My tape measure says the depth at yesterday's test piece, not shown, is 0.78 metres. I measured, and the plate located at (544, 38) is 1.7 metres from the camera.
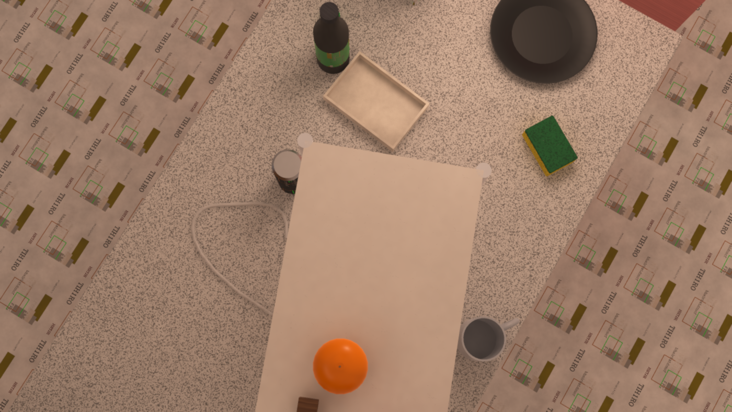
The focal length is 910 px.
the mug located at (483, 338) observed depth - 1.61 metres.
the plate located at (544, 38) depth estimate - 1.7 metres.
